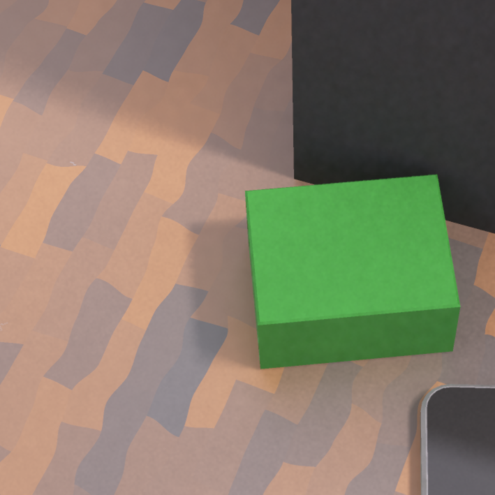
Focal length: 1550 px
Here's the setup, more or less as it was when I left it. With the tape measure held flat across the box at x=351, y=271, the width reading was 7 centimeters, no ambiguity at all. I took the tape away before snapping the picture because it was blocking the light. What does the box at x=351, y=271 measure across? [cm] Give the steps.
Physical span = 7.0 cm, as given
So the width is 7.0 cm.
